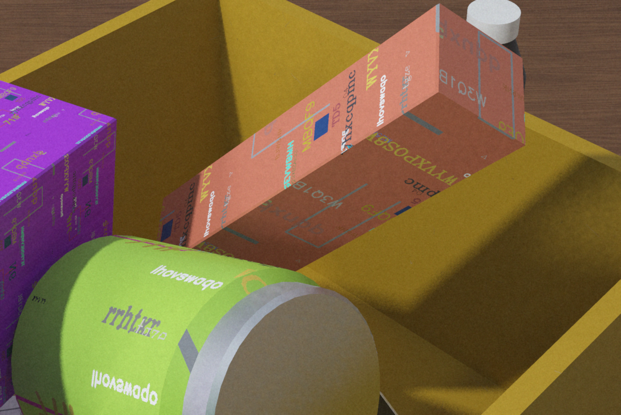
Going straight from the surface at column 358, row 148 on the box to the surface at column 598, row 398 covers 140 mm.
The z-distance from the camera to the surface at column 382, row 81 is 406 mm.
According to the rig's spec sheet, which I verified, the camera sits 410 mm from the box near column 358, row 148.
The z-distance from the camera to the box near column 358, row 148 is 410 mm.
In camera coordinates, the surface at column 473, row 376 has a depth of 620 mm.
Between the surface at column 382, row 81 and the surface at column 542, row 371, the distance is 117 mm.
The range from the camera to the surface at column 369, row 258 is 640 mm.
